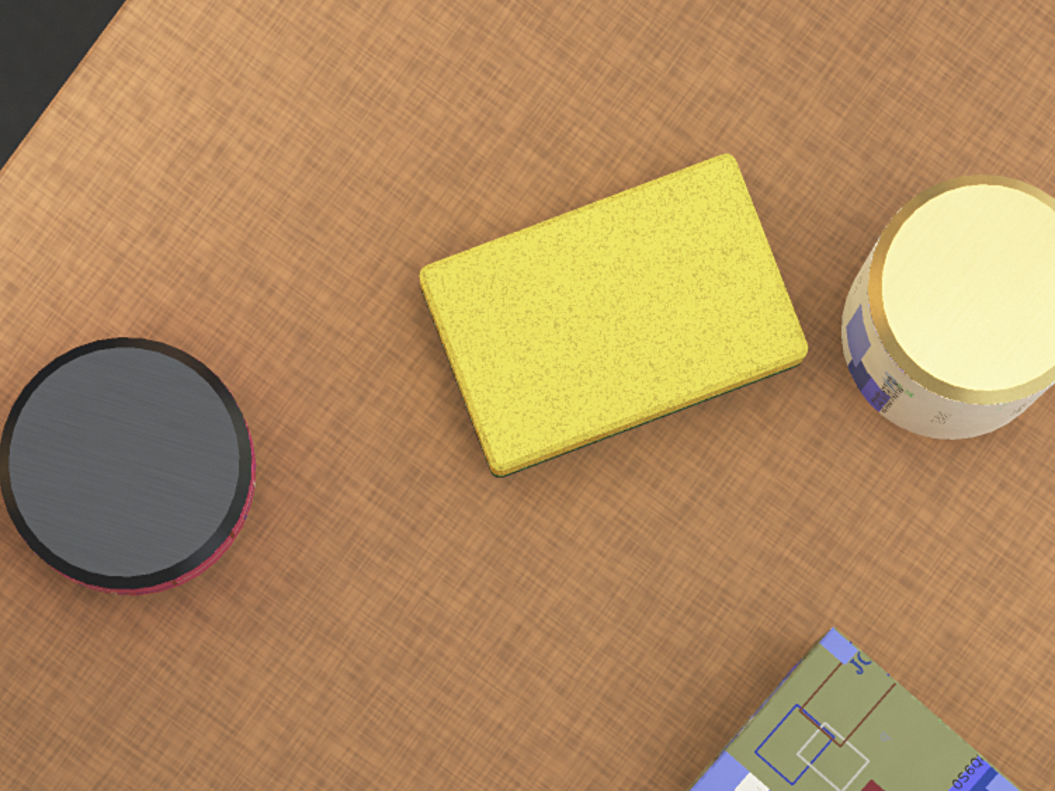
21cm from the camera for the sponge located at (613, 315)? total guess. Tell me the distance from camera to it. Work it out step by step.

True span ≈ 11.4 cm
Edges: (455, 375), (771, 255)
Span in pixels = √((771 - 455)² + (375 - 255)²) = 338 px
Focal length ≈ 4370 px
Distance from the camera = focal length × true span / span in pixels = 4370 × 11.4 / 338 = 147.4 cm
